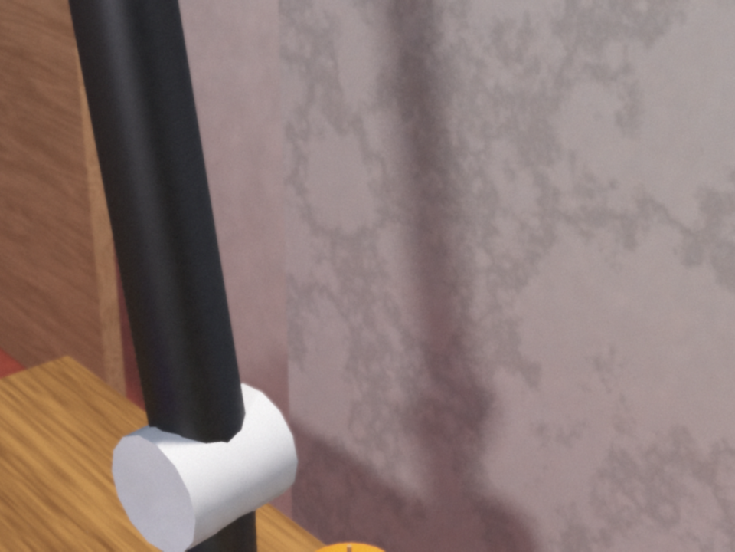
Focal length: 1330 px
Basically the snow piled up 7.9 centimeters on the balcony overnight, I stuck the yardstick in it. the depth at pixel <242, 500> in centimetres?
55.4 centimetres
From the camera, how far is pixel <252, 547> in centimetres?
58 centimetres
